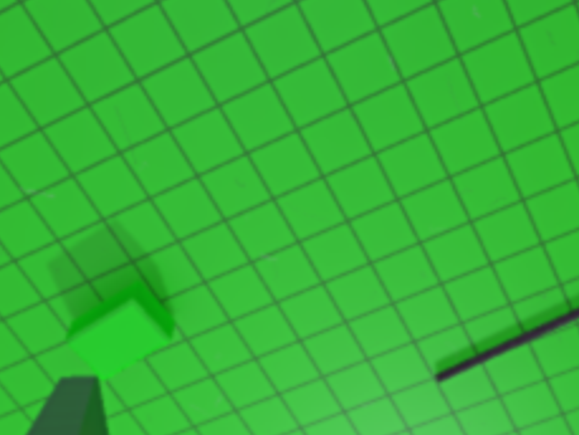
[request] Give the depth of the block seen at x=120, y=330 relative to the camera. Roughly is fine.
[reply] 0.45 m.
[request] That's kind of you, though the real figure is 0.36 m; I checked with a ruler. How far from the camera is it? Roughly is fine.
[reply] 0.36 m.
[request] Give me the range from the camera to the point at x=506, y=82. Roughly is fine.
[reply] 0.33 m.
